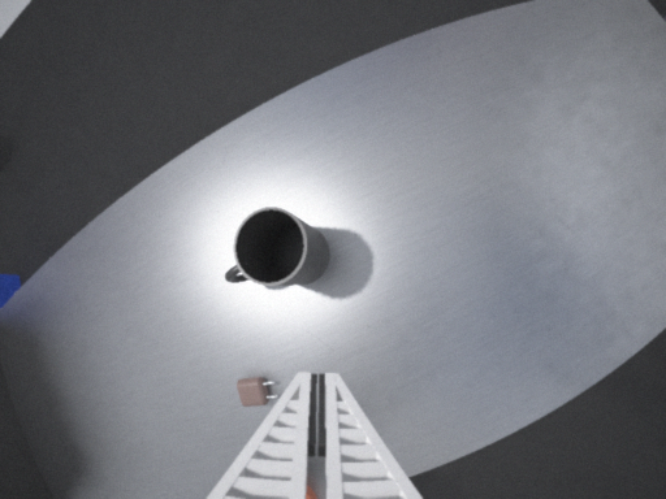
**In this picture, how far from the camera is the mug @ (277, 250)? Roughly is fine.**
42 cm

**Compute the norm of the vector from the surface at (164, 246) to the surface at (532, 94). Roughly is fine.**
59 cm

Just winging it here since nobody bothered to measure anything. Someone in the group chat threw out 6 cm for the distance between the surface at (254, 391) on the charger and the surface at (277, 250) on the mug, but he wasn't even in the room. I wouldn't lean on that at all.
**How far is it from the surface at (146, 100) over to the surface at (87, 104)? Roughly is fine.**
51 cm

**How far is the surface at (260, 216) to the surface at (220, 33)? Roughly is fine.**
137 cm

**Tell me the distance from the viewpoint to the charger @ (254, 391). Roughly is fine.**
40 cm

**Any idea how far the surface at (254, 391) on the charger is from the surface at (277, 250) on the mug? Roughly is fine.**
19 cm

